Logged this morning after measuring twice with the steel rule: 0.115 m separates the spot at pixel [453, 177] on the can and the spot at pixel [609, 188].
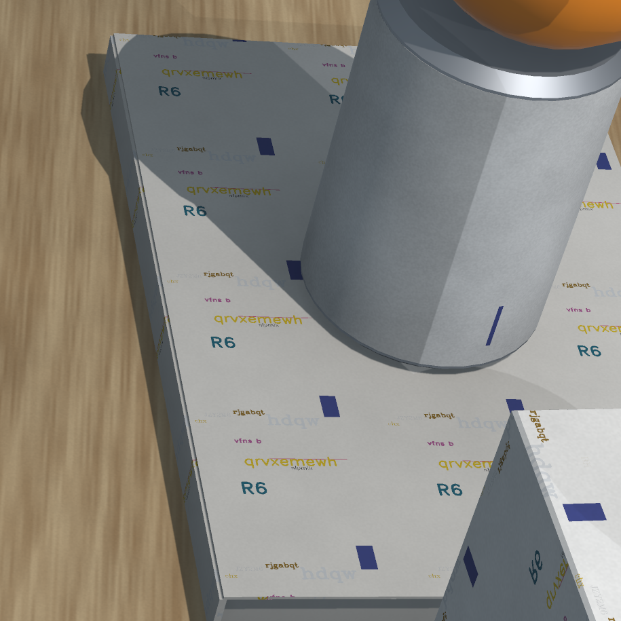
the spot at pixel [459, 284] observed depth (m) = 0.606
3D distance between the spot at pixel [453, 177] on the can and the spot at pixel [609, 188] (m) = 0.115
